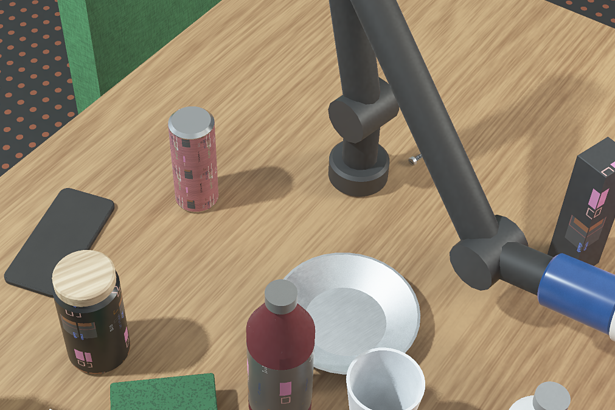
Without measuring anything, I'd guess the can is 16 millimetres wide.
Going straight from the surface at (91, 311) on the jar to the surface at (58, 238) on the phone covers 223 millimetres.
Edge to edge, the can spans 51 millimetres.
